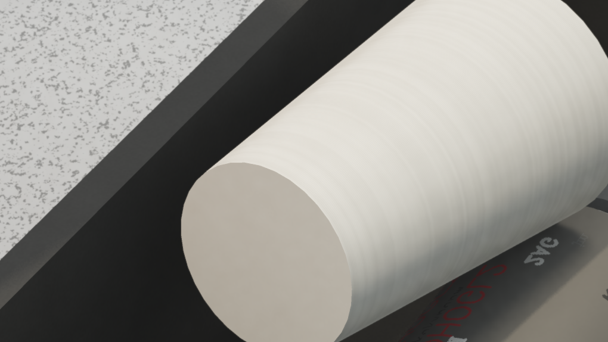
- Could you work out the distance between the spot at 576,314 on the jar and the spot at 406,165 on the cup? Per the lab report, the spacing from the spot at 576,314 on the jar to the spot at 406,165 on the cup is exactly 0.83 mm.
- Roughly 78 mm. The 0.83 mm figure must have the wrong number or unit.
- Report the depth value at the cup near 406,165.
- It's about 536 mm away.
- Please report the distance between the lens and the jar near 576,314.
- The jar near 576,314 sits about 589 mm away.
